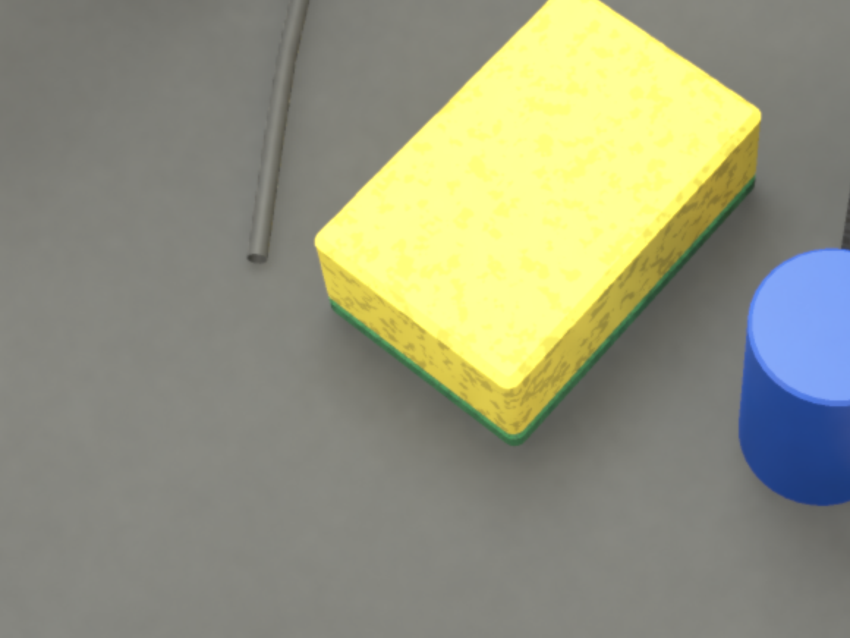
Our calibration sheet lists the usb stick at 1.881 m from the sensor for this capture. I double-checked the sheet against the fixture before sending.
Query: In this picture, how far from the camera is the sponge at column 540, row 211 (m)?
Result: That's 0.555 m.
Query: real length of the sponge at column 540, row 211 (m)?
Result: That's around 0.098 m.
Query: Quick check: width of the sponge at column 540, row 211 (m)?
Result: About 0.067 m across.
